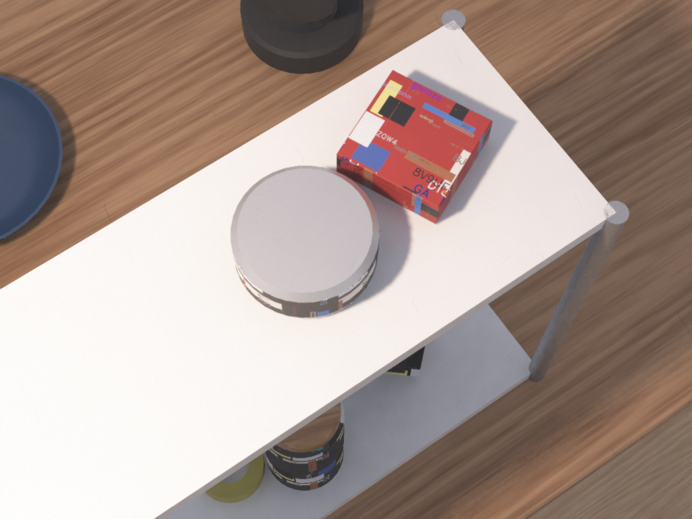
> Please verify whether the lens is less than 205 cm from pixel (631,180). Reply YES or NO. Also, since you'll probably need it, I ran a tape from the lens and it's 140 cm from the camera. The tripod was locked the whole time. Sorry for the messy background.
YES
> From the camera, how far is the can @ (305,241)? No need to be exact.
87 cm
